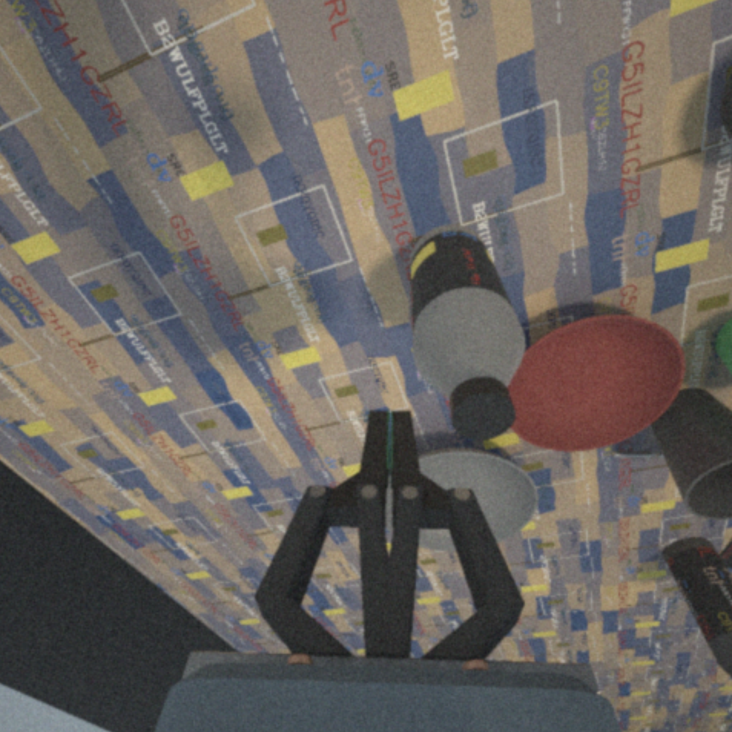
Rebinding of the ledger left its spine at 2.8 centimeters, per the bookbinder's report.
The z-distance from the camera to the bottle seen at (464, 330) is 22.5 centimeters.
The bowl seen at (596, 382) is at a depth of 40.9 centimeters.
